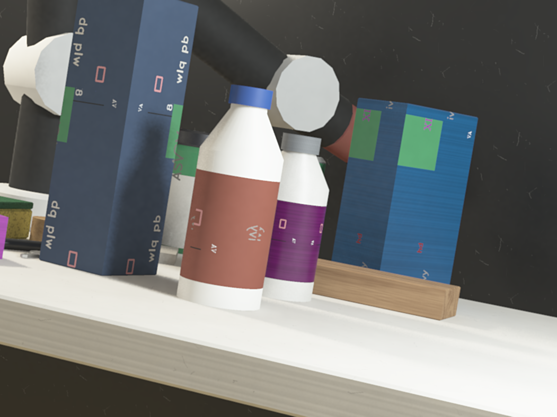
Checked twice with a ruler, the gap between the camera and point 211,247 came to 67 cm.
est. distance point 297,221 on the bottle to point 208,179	8.9 cm.
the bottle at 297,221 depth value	74.3 cm.
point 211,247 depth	67 cm.
